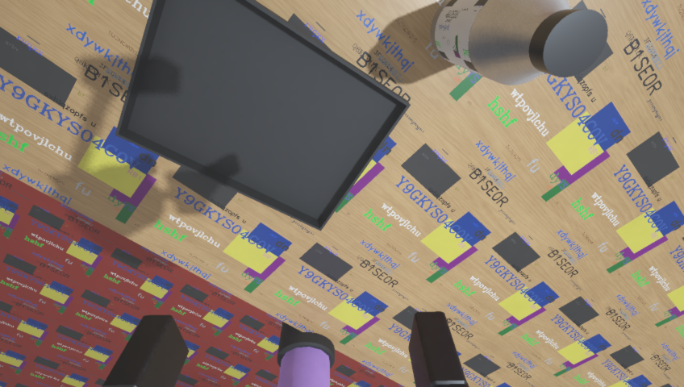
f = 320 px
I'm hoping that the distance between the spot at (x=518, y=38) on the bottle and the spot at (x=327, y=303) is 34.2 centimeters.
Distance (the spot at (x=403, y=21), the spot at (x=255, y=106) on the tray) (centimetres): 15.8
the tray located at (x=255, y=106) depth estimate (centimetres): 31.2
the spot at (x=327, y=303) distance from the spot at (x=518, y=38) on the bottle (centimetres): 39.3
